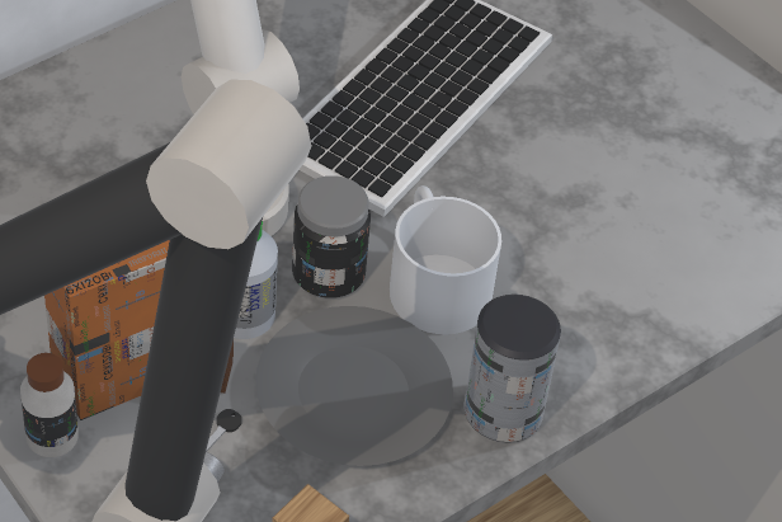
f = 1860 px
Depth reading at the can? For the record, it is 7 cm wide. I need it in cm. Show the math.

Actual size = 7.0 cm, as given
Edge pixels: (471, 360), (551, 376)
Size in the image = √((551 - 471)² + (376 - 360)²) = 82 px
Distance from the camera = focal length · actual size / size in the image = 1860 · 7.0 / 82 = 158.8 cm
